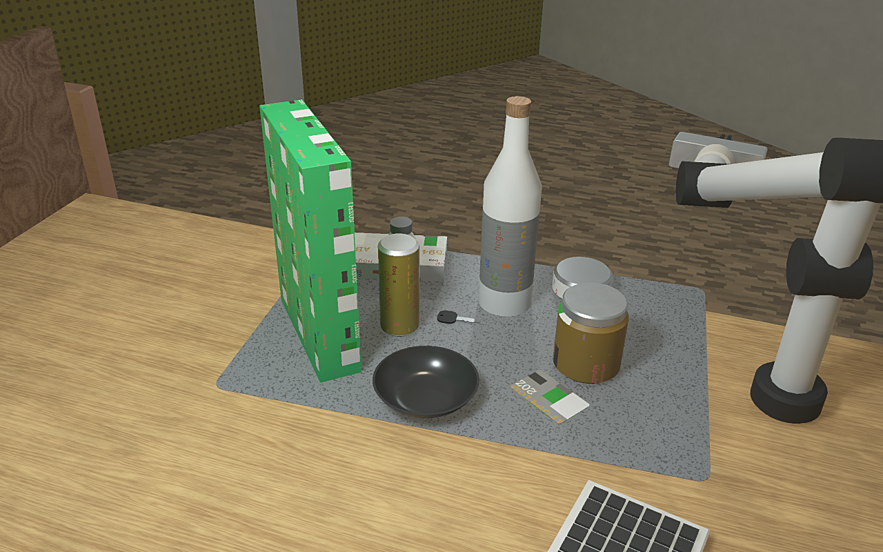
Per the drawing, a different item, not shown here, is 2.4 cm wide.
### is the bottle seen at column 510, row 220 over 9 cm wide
no

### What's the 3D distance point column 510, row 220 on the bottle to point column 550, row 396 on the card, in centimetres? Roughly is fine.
23 cm

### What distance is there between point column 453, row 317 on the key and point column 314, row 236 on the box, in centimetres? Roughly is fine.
29 cm

